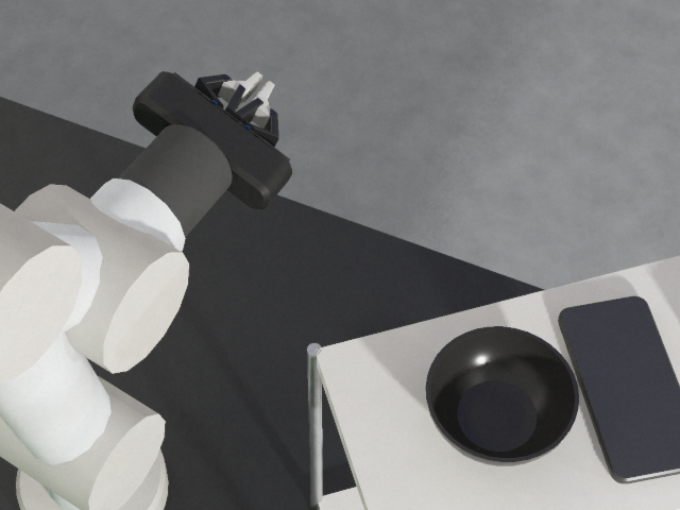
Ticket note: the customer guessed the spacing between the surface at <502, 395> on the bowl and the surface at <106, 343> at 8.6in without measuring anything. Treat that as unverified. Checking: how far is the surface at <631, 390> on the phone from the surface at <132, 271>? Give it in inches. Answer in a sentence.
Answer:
The surface at <631, 390> on the phone and the surface at <132, 271> are 14.7in apart.
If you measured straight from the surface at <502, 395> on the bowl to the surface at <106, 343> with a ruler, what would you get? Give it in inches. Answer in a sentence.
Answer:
From the surface at <502, 395> on the bowl to the surface at <106, 343> it is 11.4in.
